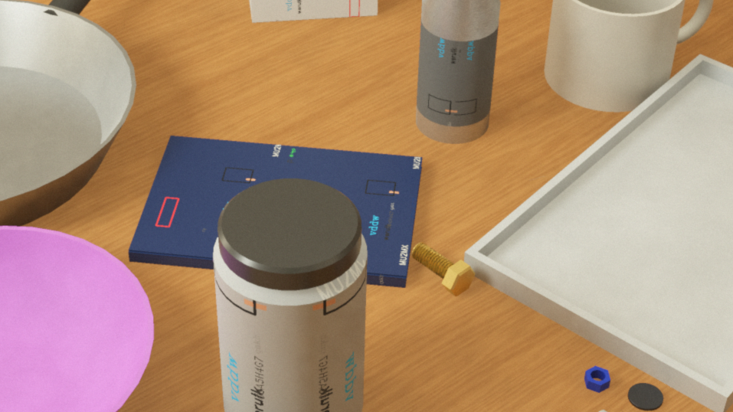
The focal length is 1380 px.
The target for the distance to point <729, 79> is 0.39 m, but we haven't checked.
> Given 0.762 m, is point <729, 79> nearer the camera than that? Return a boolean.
False
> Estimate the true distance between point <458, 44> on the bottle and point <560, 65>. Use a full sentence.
A string stretched from point <458, 44> on the bottle to point <560, 65> would measure 0.116 m.
